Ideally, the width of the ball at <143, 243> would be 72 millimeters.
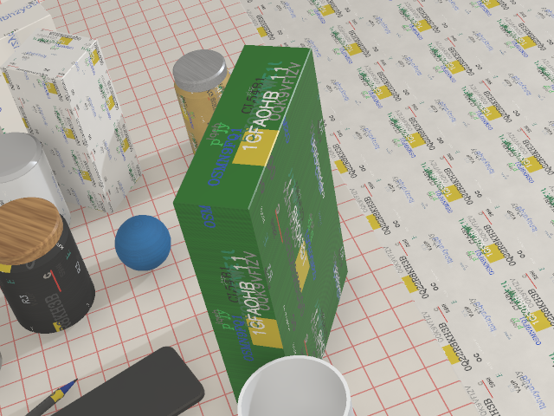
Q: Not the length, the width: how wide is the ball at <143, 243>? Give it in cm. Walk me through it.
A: Distance ≈ 106.2 cm
Endpoints: (115, 243), (170, 243)
Apparent size = 170 - 115 = 55 px
Focal length ≈ 1070 px
True size = distance · apparent size / focal length = 106.2 · 55 / 1070 = 5.5 cm
